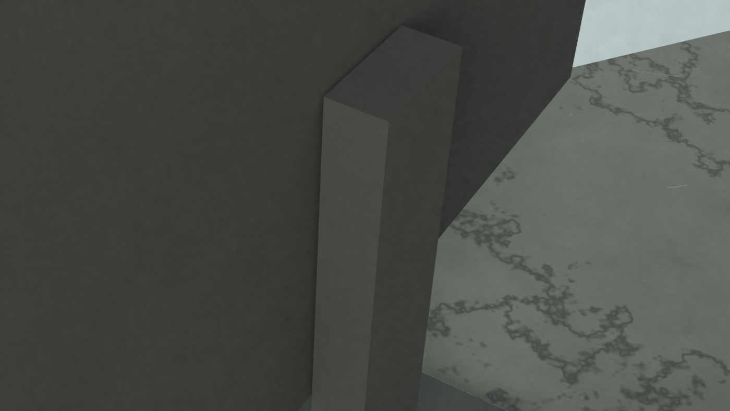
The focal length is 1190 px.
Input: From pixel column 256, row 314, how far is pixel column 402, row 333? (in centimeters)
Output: 9.2 cm
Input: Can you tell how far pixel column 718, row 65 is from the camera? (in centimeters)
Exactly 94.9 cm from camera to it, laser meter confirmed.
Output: 94.9 cm
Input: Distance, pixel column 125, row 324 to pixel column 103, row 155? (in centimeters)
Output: 6.2 cm
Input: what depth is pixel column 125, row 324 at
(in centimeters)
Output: 34.3 cm
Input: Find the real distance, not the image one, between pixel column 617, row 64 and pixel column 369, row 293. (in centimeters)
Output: 55.4 cm
